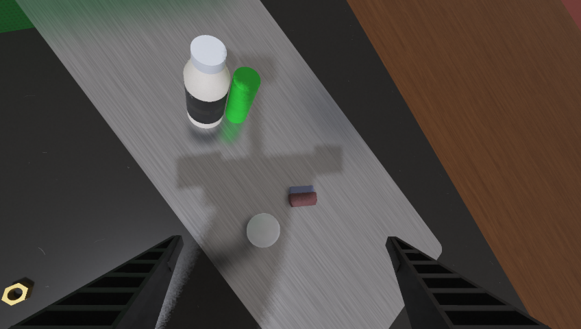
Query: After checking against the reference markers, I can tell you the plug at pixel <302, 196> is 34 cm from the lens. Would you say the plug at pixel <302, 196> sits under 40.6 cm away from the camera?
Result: Yes.
